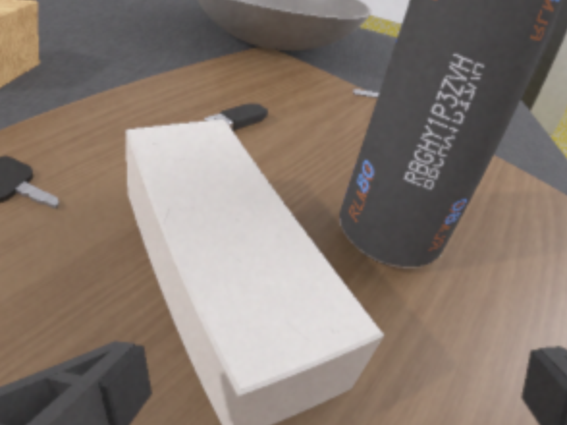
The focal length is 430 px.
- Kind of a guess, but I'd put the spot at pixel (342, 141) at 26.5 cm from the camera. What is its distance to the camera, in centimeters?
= 26.4
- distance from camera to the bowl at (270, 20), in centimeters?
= 31.3
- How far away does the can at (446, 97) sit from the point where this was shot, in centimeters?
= 13.2
